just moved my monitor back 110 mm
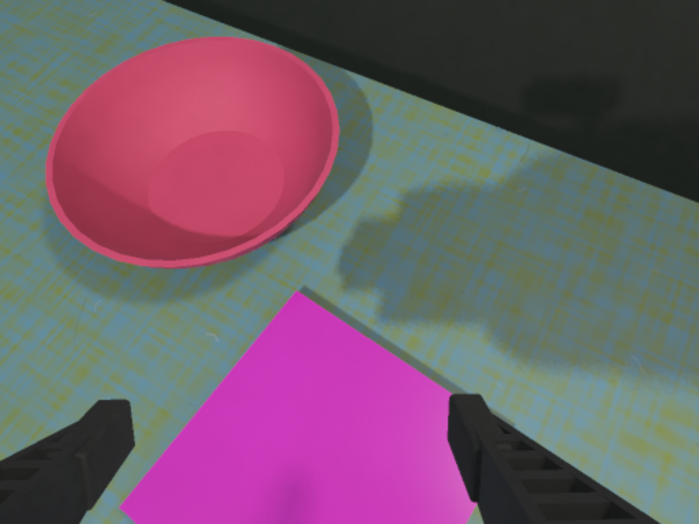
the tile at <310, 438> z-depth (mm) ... 194
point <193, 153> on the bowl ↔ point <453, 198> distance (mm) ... 143
